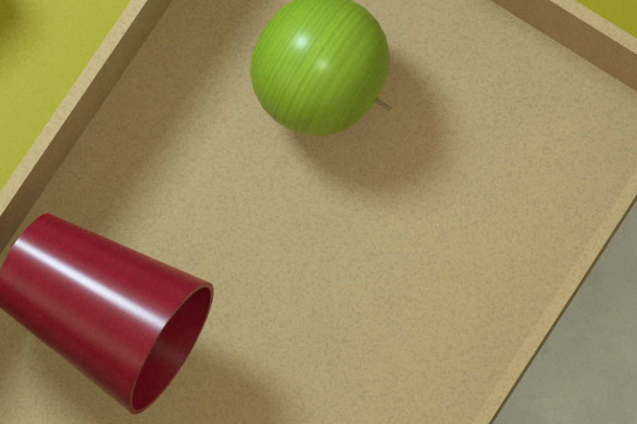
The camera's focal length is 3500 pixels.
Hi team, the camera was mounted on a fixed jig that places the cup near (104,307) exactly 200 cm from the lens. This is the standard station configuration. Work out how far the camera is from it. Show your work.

Depth ≈ 200.0 cm (given)
No estimate is needed, so the answer is 200.0 cm.
